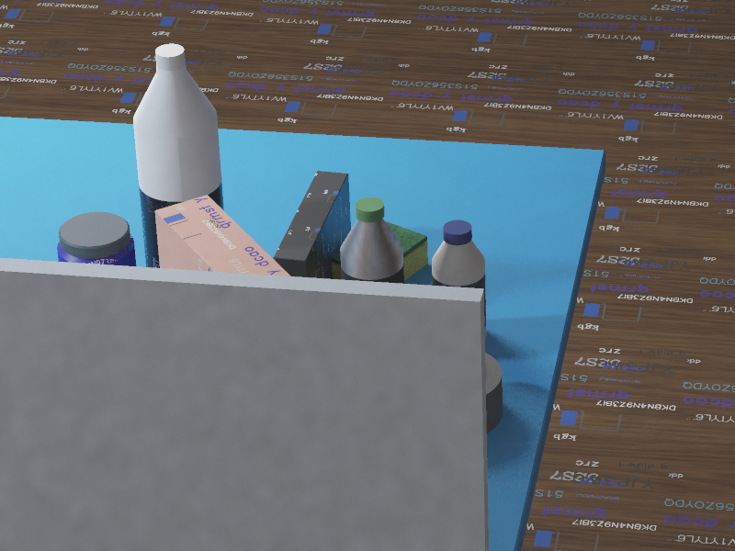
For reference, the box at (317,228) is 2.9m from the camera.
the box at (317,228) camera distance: 2.9m.
